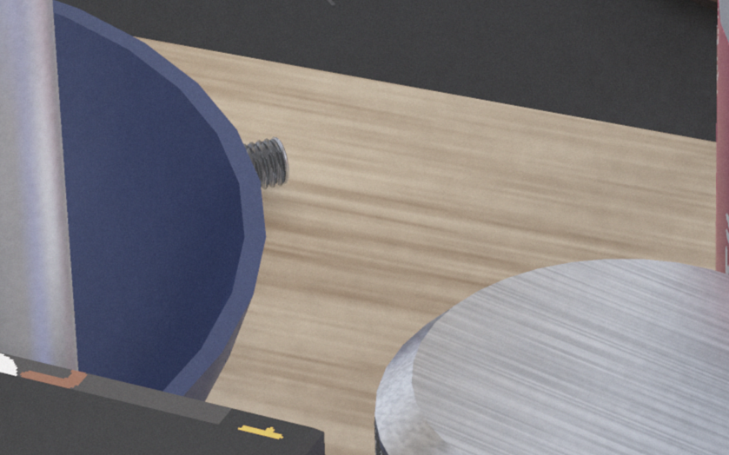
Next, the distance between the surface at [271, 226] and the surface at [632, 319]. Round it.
It's about 26 cm.
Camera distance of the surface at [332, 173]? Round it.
Roughly 82 cm.
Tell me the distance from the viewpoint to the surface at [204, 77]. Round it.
Somewhere near 85 cm.
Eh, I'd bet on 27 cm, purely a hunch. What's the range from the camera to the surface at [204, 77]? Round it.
I'd say 85 cm.
